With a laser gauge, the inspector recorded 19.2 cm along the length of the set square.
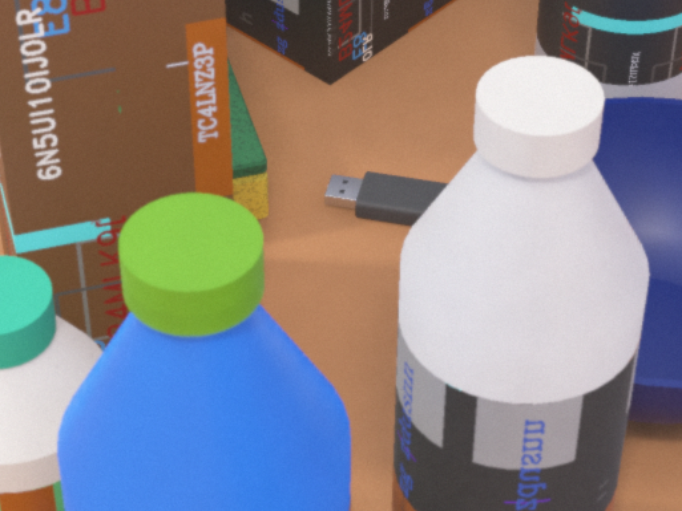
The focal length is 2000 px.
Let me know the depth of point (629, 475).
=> 63.1 cm.
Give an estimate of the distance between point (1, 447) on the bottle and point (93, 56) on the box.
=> 11 cm.
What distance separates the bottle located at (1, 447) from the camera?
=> 52.5 cm.
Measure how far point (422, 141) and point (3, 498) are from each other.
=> 26.8 cm.
